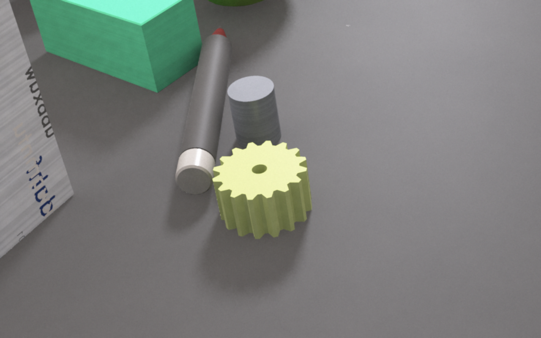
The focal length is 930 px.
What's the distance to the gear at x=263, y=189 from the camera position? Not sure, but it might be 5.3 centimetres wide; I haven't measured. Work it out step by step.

Real size ≈ 4.1 cm
Edge pixels: (216, 196), (309, 183)
Size in the image = sqrt((309 - 216)^2 + (196 - 183)^2) = 94 px
Distance from the camera = focal length * real size / size in the image = 930 * 4.1 / 94 = 40.6 cm
